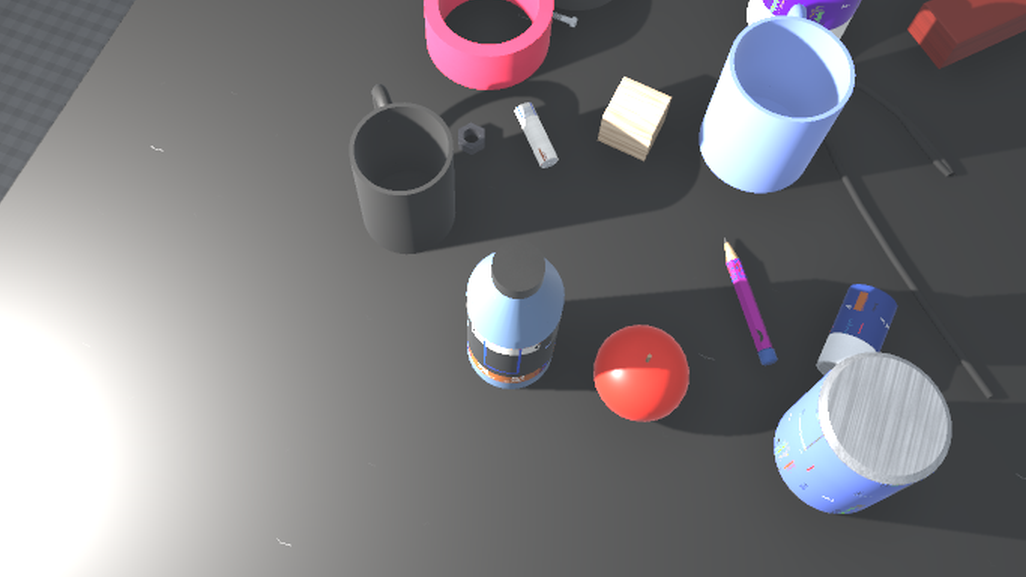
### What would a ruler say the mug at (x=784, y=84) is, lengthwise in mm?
Roughly 130 millimeters at its longest.

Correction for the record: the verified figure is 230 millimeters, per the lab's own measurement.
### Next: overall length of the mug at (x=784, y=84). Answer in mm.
230 millimeters end to end.

